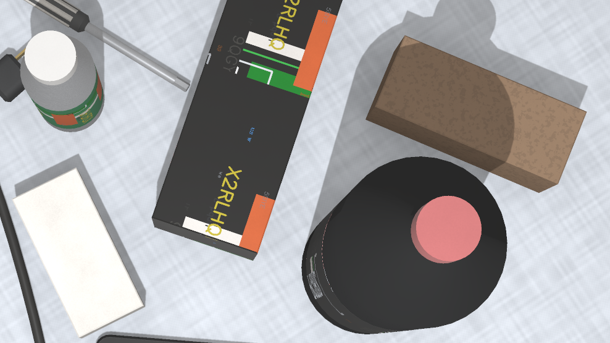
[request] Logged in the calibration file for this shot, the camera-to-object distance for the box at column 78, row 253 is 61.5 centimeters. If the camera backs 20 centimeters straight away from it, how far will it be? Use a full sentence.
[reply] Going by the figure you gave, it's 81.5 centimeters.
